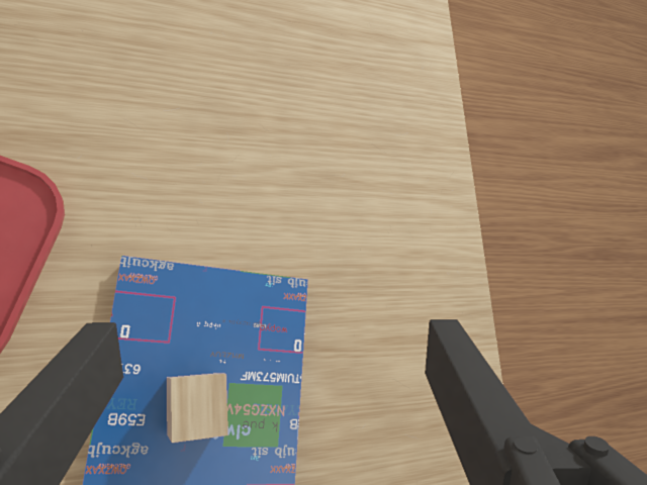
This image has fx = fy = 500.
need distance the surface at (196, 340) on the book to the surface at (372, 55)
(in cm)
37.1cm

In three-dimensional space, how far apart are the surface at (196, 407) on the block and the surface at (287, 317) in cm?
11.7cm

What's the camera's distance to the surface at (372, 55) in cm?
57.1cm

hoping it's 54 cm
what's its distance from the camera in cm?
57.1cm

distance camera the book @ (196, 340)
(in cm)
41.2cm

